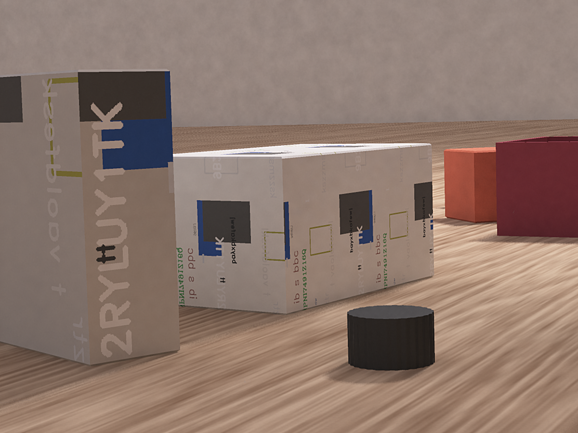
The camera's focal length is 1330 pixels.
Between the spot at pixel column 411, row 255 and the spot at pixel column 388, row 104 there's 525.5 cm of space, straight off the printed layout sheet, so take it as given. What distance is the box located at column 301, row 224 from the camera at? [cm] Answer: That's 72.5 cm.
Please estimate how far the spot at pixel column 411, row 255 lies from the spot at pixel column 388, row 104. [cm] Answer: 525.5 cm
